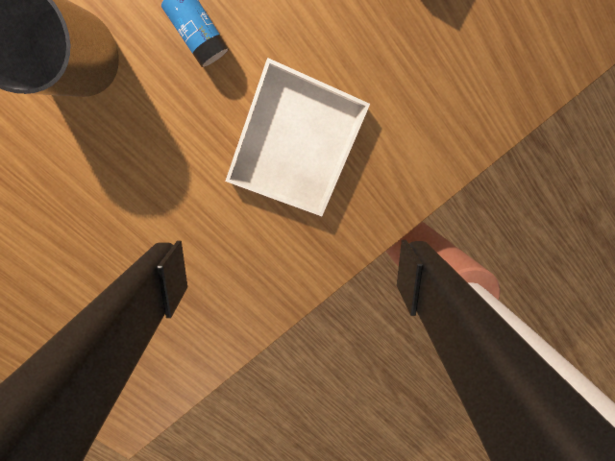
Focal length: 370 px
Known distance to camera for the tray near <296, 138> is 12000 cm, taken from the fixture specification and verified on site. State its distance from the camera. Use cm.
I think there's been a mix-up: it looks like 41.1 cm, not 12000 cm.
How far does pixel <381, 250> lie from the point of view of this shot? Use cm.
Roughly 46.9 cm.
